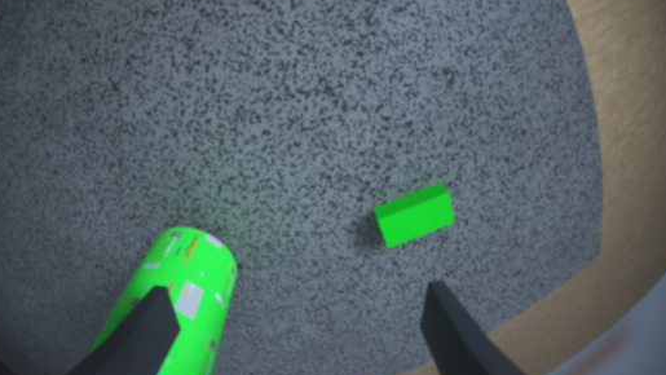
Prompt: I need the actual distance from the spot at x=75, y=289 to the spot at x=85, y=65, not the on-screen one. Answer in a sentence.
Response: I'd say 23.5 cm.

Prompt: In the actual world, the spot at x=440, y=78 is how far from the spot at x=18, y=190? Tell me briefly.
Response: Somewhere around 34.9 cm.

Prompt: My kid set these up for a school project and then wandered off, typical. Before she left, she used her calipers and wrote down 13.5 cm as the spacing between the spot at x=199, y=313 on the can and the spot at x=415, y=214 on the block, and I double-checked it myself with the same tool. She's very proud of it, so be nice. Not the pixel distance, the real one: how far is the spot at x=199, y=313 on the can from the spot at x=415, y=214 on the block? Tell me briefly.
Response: Straight line: 13.5 cm.

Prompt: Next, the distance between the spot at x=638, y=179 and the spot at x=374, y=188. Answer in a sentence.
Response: It comes to 247.4 cm.

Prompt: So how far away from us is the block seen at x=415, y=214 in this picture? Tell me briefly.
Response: 17.3 cm.

